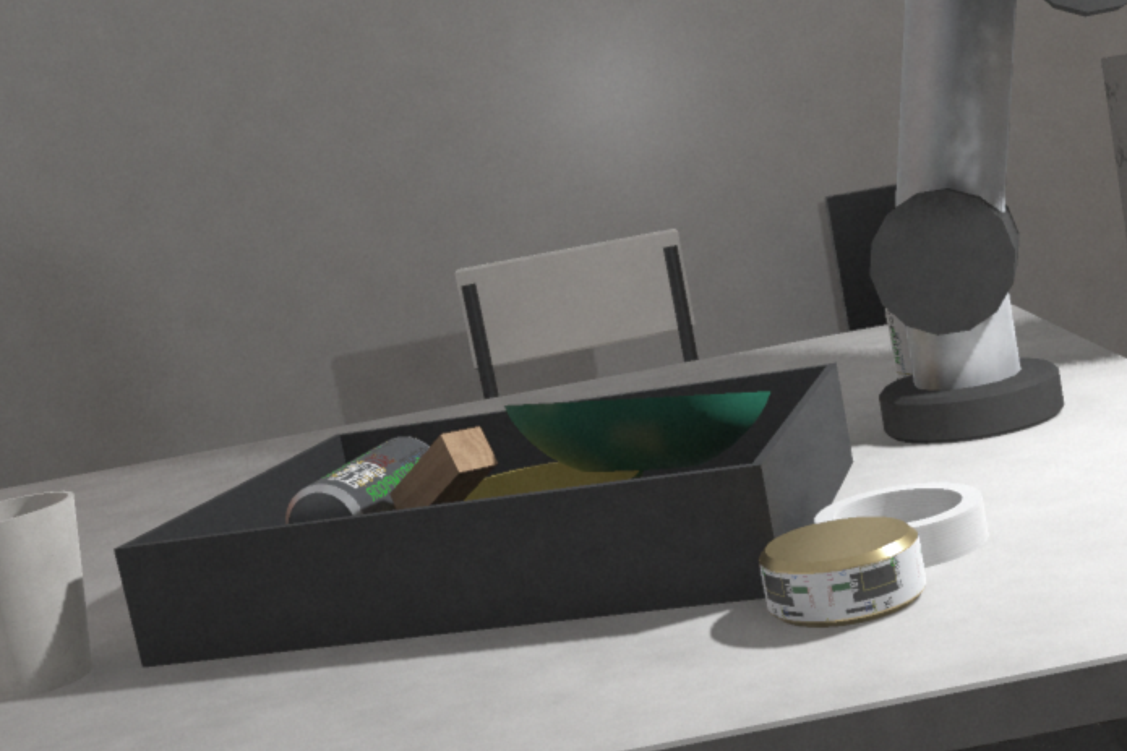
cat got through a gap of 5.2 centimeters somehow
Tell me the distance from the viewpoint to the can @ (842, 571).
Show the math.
Physical span ≈ 8.2 cm
Opposite edges: (764, 585), (921, 559)
Span in pixels = √((921 − 764)² + (585 − 559)²) = 159 px
Focal length ≈ 1570 px
Distance = focal length × physical span / span in pixels = 1570 × 8.2 / 159 = 81.0 cm
